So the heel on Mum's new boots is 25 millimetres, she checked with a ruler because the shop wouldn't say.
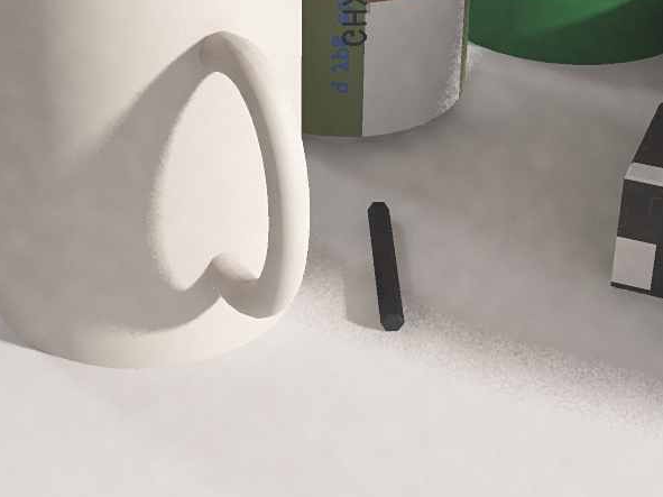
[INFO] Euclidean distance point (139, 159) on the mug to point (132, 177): 5 millimetres.
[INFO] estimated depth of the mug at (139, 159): 436 millimetres.
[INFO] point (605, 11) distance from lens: 603 millimetres.
